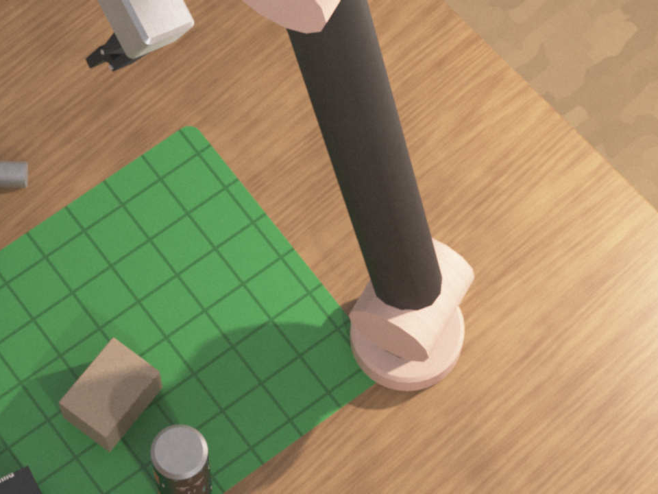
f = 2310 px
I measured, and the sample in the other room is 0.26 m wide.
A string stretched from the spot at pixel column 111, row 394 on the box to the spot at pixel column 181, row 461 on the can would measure 0.14 m.
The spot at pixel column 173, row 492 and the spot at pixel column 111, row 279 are 0.27 m apart.
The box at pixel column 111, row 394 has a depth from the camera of 2.25 m.
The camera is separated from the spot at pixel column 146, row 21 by 1.92 m.
